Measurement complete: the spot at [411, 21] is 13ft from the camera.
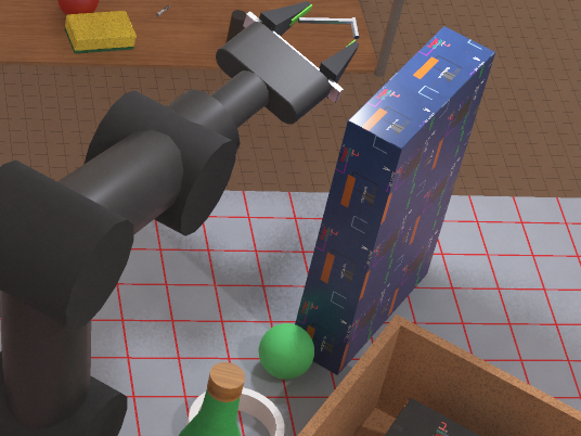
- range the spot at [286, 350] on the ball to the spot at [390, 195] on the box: 0.6ft
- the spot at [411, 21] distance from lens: 13ft
